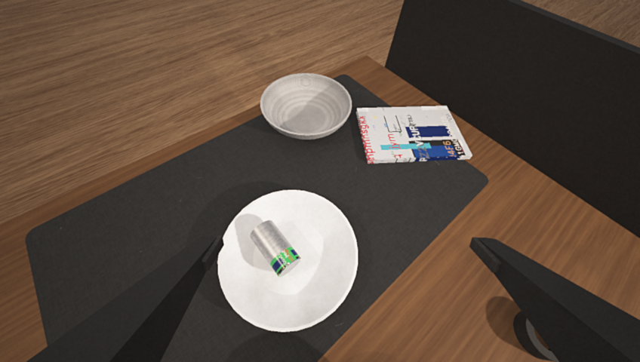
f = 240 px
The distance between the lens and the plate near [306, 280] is 11 inches.
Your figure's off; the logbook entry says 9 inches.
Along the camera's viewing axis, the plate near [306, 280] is 9 inches out.
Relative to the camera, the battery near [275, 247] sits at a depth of 8 inches.
